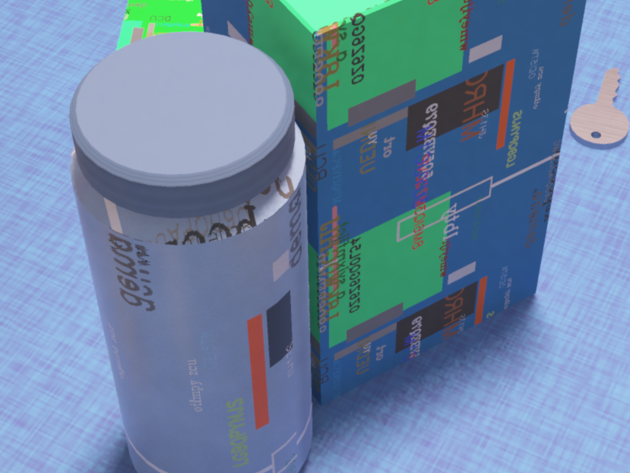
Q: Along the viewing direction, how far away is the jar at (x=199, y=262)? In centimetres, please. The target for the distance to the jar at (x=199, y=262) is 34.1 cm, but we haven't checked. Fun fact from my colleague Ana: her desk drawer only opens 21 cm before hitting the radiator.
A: 33.5 centimetres
